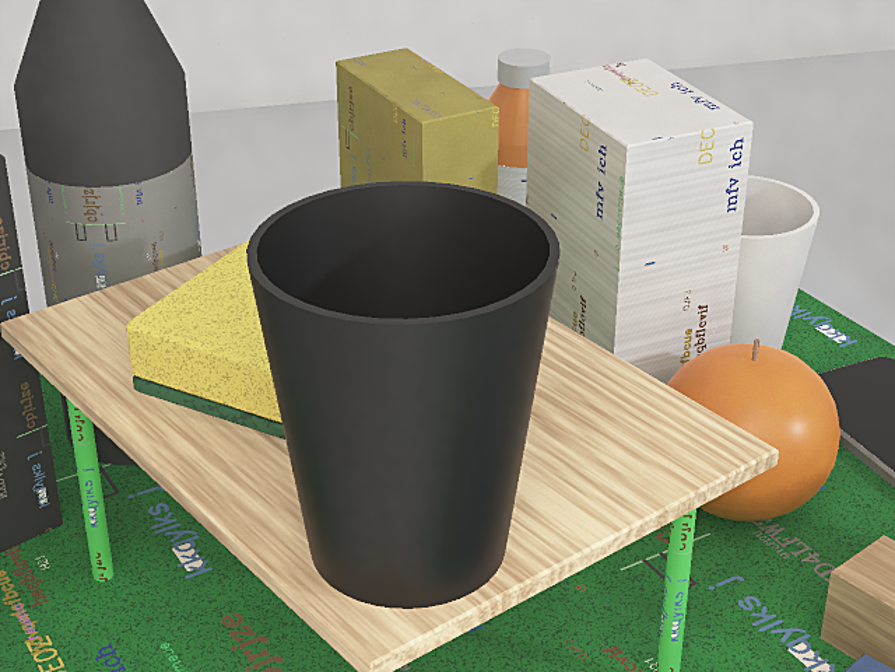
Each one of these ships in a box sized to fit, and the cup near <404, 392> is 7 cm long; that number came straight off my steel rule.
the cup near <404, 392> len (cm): 7
